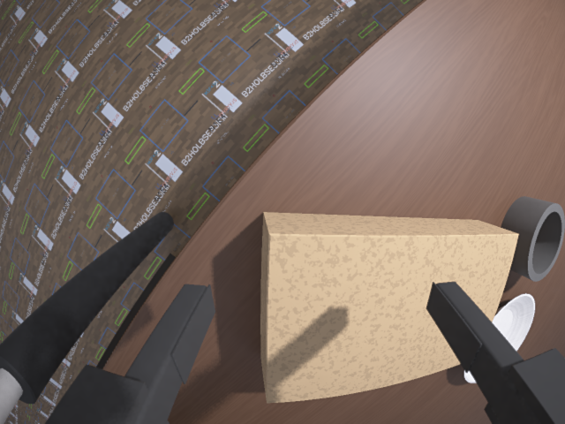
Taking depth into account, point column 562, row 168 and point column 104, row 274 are 86 centimeters apart.
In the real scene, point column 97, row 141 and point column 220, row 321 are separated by 110 centimeters, point to point.
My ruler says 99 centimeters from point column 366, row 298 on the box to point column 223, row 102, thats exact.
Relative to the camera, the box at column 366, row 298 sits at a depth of 16 centimeters.
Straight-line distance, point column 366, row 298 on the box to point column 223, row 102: 99 centimeters.
